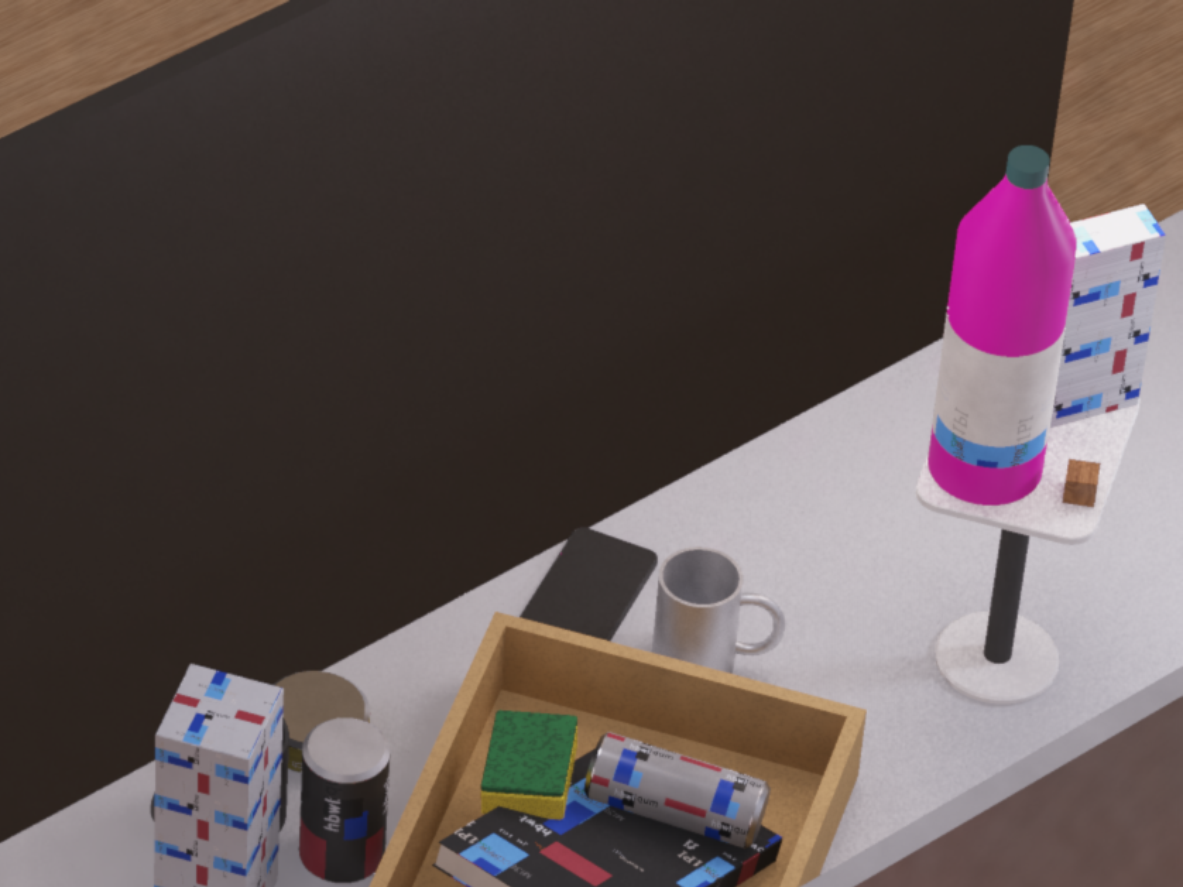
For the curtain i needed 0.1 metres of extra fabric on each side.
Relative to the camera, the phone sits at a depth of 5.02 metres.
